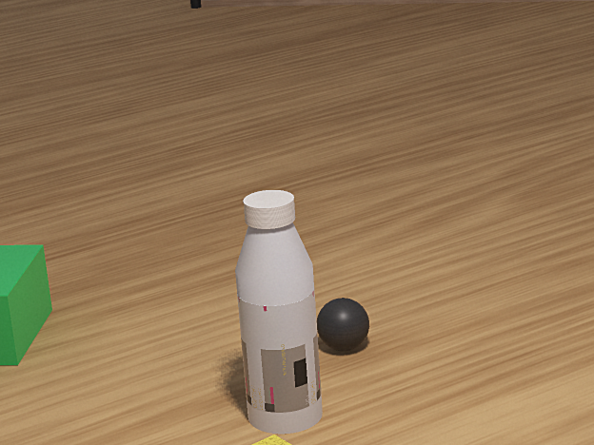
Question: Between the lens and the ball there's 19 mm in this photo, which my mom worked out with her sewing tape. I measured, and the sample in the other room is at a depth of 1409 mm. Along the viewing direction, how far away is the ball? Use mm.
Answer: It looks closer to 958 mm, so I'd double-check that 19 mm.

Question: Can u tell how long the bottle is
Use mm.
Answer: 151 mm

